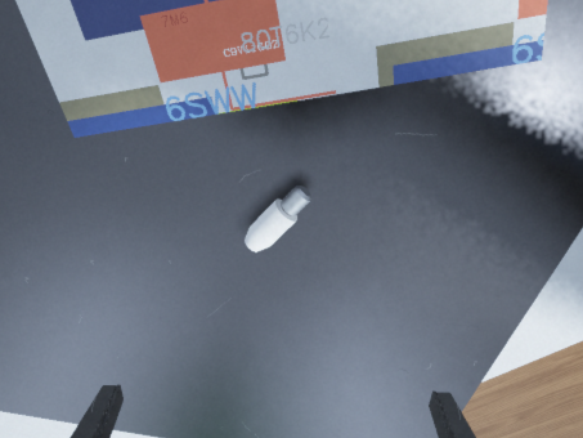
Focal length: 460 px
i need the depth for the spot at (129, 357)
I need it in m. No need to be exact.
0.29

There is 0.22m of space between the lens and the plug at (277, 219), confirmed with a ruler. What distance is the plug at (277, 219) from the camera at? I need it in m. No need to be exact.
0.22

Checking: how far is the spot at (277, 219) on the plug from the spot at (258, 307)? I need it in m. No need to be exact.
0.07

